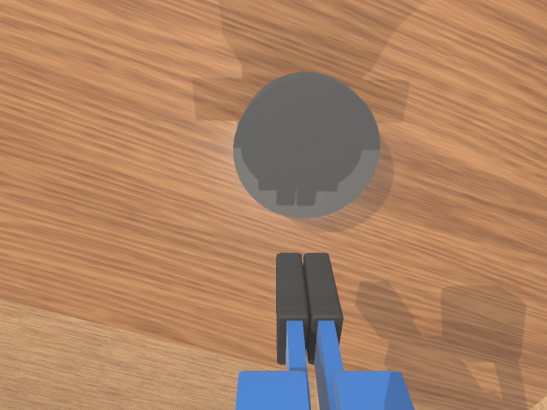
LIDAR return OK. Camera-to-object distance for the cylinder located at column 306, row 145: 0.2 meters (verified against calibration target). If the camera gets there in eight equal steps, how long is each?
0.025 meters
